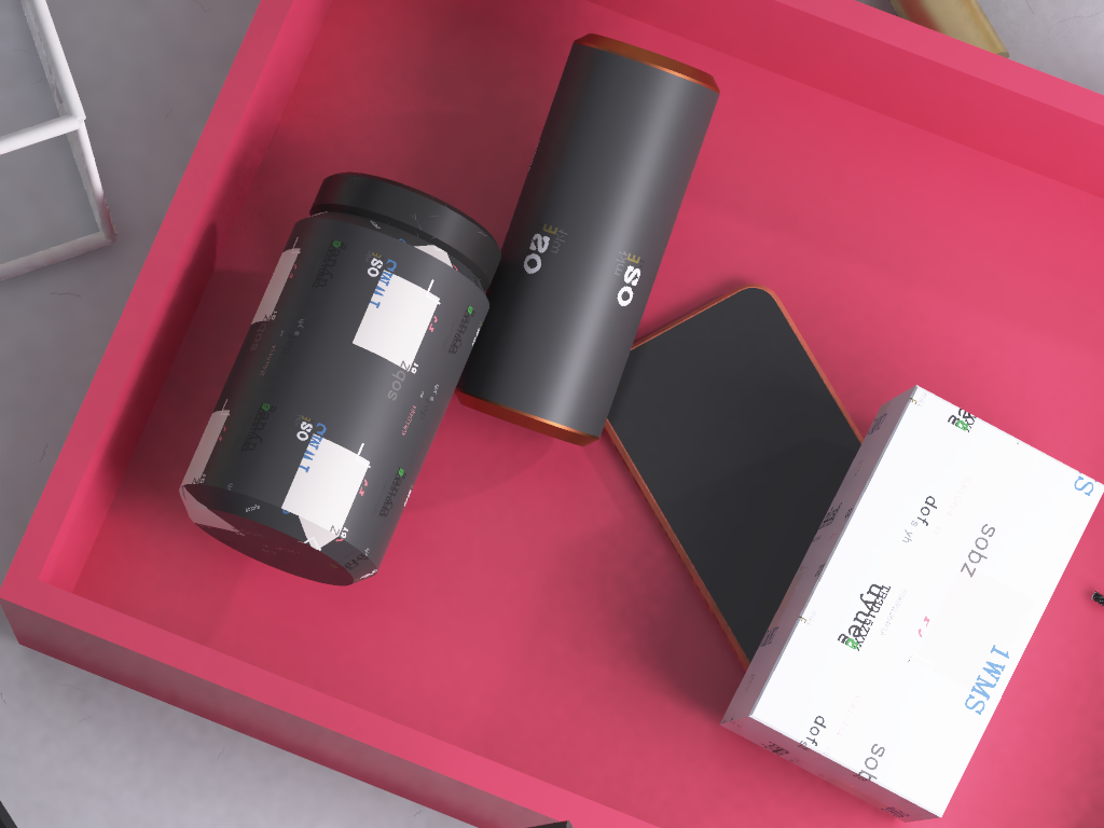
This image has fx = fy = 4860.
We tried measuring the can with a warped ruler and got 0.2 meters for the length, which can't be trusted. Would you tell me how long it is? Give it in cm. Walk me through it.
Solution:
Depth ≈ 163.9 cm
Edge pixels: (521, 426), (652, 52)
Span in pixels = √((652 − 521)² + (426 − 52)²) = 396 px
Physical span = depth × span in pixels / focal length = 163.9 × 396 / 4860 = 13.4 cm
